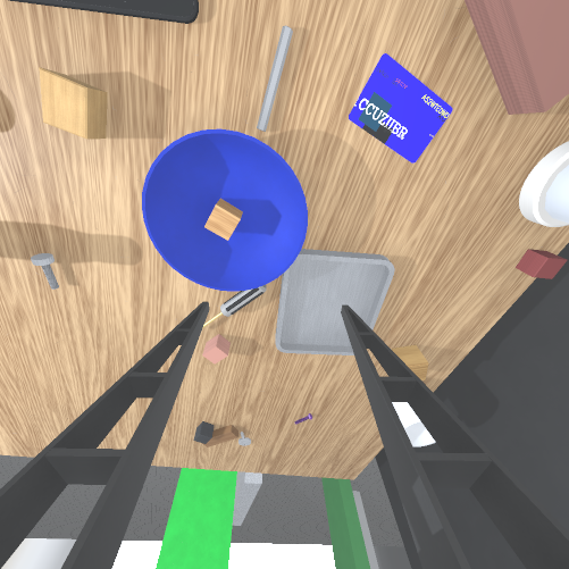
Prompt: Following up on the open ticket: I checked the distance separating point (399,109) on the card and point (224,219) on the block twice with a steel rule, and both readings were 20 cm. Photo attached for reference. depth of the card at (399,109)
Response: roughly 23.6 cm

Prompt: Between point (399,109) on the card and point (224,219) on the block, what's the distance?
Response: 20 cm

